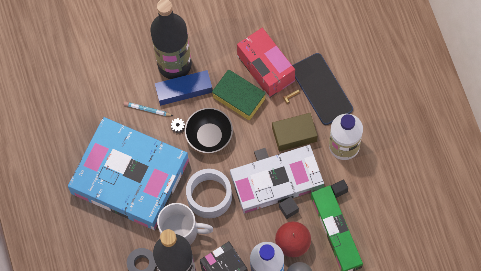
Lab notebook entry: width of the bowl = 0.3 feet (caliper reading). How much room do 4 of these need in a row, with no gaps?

1.2 feet

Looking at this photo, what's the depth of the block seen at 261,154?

8.7 feet

